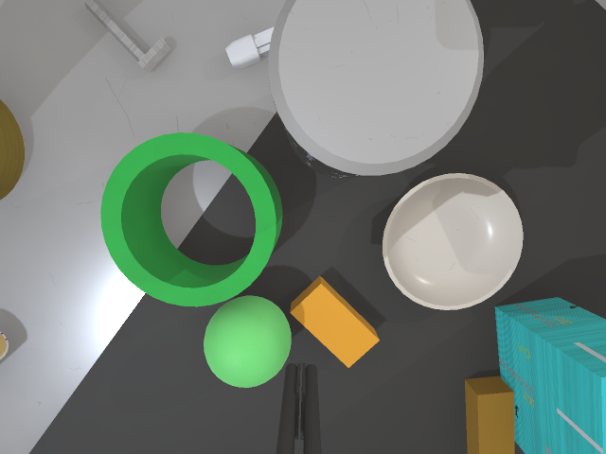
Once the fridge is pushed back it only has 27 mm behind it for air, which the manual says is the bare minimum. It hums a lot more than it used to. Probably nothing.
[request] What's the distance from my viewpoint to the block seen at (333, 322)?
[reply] Approx. 214 mm
